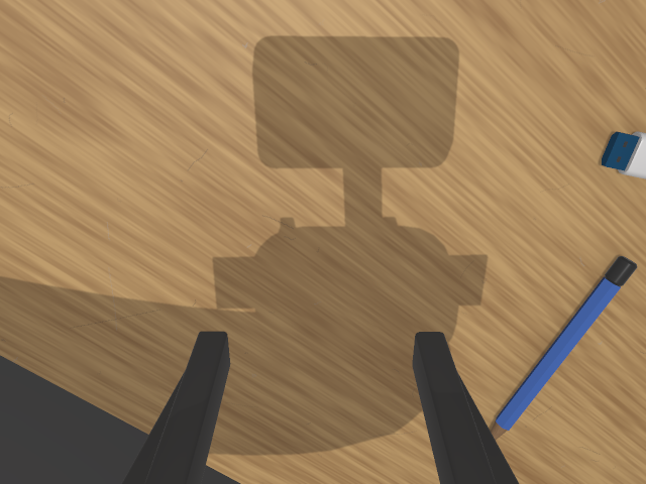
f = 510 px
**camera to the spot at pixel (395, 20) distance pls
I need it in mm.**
186 millimetres.

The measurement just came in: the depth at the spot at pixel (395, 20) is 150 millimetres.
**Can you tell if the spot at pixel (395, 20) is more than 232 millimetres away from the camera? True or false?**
False.

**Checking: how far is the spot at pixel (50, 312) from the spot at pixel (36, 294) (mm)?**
8 millimetres.

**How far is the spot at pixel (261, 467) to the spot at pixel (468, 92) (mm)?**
169 millimetres.

